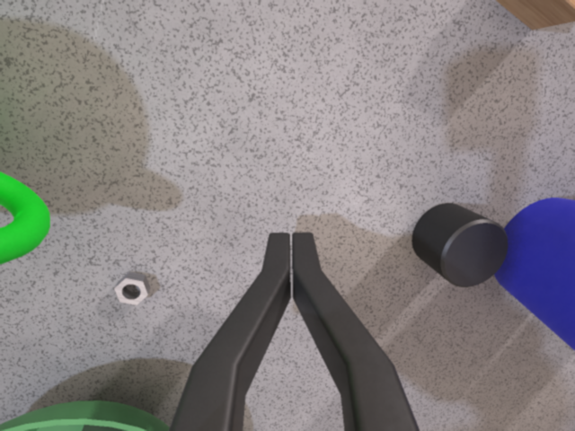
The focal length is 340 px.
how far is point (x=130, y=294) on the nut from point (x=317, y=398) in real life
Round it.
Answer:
13 cm
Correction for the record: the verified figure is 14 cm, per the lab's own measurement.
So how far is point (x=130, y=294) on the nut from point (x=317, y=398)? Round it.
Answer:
14 cm
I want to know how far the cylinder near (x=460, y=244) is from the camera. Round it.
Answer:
17 cm
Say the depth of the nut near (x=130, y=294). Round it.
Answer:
18 cm
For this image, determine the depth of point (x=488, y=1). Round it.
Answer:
17 cm
